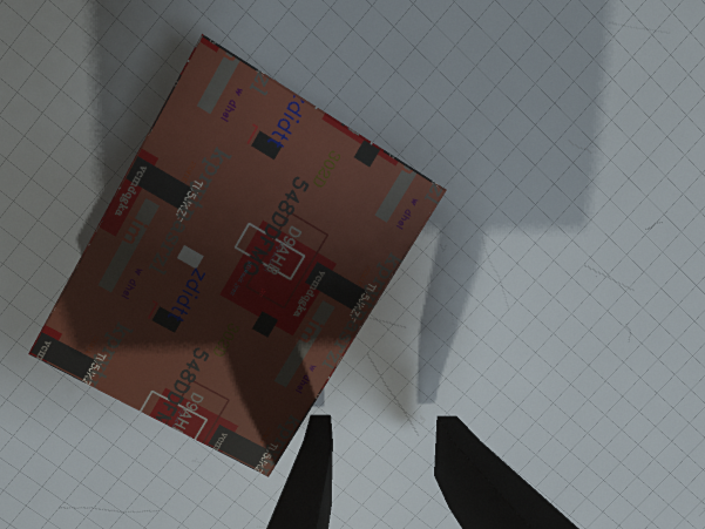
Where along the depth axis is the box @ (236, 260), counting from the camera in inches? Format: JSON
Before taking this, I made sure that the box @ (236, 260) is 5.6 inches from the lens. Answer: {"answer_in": 5.6}
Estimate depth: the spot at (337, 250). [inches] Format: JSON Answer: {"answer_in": 5.7}
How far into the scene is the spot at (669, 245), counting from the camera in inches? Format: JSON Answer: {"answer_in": 8.6}
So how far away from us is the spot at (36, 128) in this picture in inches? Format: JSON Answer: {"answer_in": 7}
